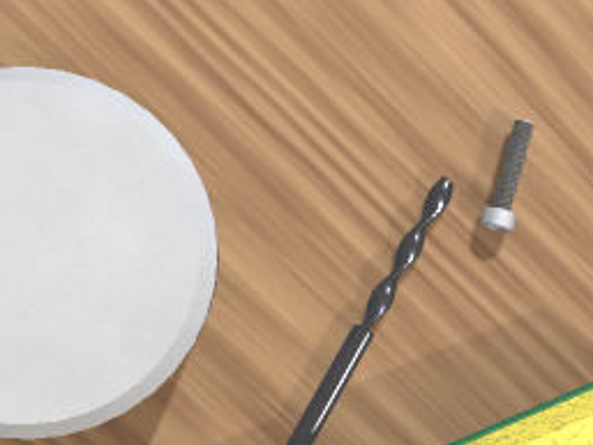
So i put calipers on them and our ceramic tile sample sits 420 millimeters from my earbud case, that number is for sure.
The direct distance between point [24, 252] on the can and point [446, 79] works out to 123 millimeters.
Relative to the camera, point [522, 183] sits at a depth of 227 millimeters.
